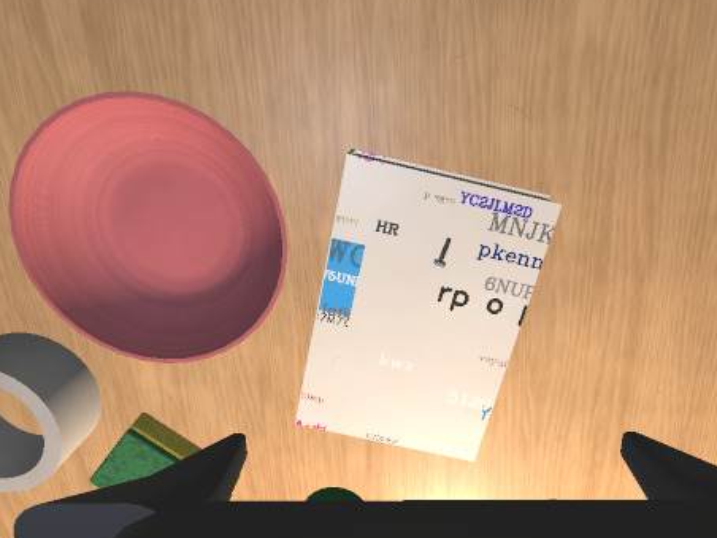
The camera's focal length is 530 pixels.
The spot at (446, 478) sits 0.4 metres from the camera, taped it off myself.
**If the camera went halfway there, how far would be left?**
0.2 metres

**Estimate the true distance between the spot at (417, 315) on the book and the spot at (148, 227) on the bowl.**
0.185 metres

